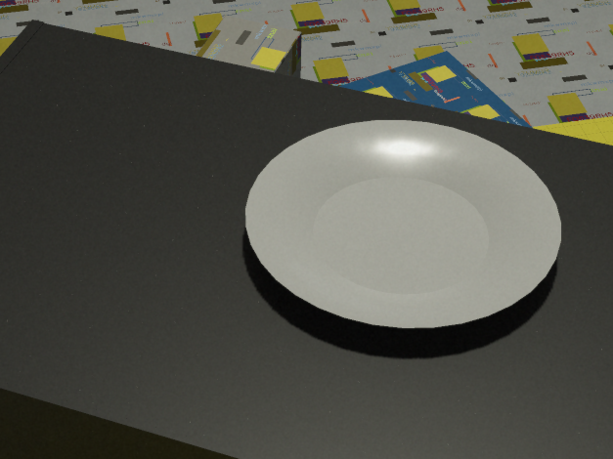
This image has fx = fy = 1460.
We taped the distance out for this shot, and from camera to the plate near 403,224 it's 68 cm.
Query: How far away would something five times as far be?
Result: 340 cm
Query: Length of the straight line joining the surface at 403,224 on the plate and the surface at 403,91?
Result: About 30.9 cm
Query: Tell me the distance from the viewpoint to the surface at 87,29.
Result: About 224.5 cm
